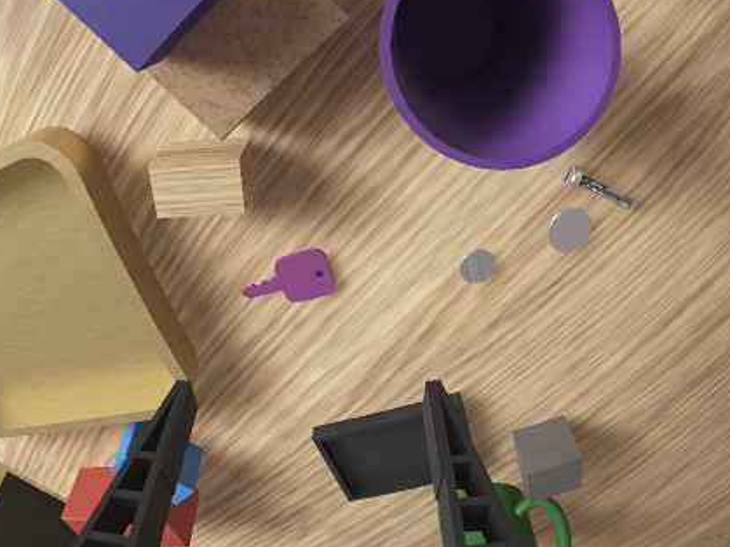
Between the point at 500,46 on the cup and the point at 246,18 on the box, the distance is 10.1 centimetres.
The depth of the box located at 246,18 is 16.3 centimetres.
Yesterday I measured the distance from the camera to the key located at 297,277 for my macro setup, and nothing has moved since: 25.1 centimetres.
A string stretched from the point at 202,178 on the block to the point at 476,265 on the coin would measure 14 centimetres.
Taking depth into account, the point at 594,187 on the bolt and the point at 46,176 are 26.9 centimetres apart.
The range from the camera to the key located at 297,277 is 25.1 centimetres.
